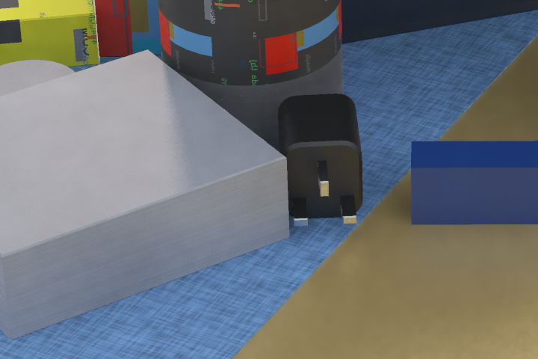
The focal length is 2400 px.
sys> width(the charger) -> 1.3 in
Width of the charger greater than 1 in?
yes

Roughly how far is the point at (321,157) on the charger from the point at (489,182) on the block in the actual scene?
2.9 in

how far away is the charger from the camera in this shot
41.8 in

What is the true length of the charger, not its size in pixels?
2.3 in

